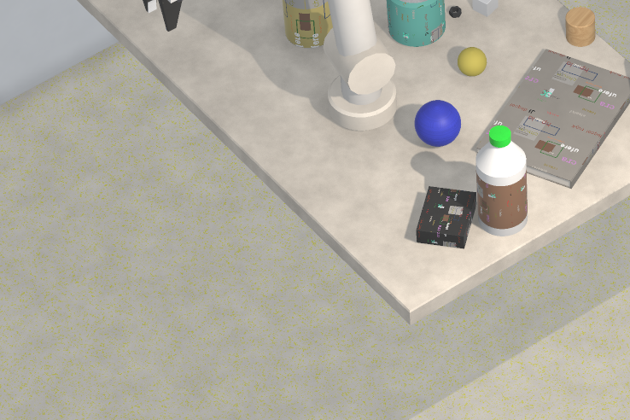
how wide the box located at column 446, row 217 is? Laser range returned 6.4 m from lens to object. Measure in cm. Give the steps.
Distance from the camera = 640.0 cm (your figure)
Endpoints: (421, 213), (471, 221)
Span in the image = sqrt((471 - 421)^2 + (221 - 213)^2) = 51 px
Focal length ≈ 3880 px
Actual span = distance from the camera * span in the image / focal length = 640.0 * 51 / 3880 = 8.4 cm
